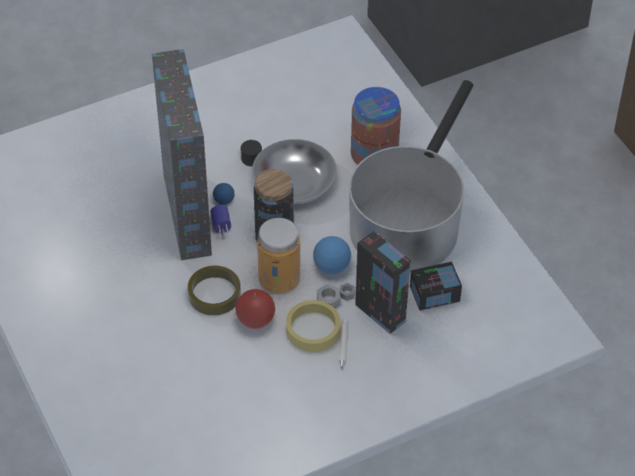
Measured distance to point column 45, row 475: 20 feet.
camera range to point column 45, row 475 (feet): 20
